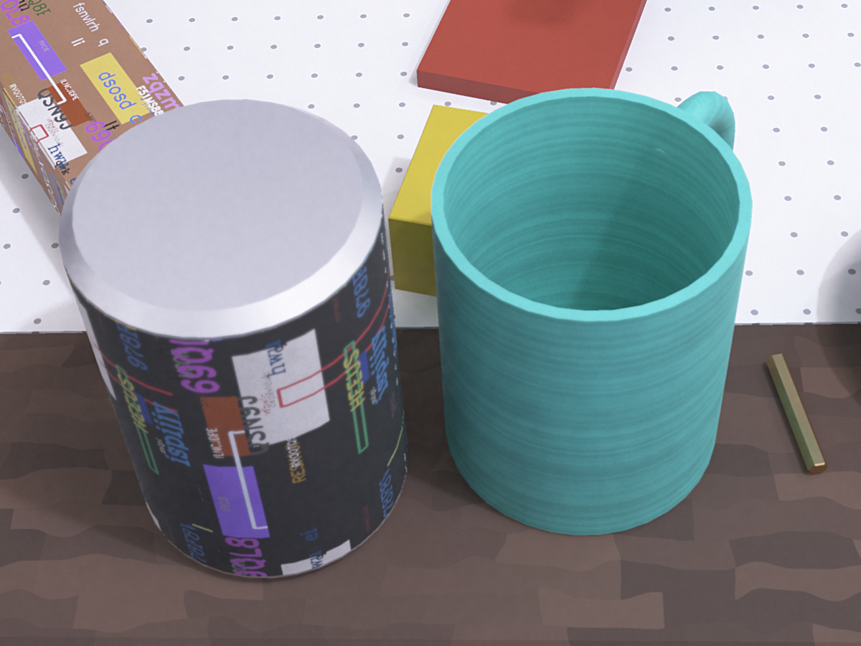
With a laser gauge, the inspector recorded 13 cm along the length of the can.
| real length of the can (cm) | 13 |
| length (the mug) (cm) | 12 |
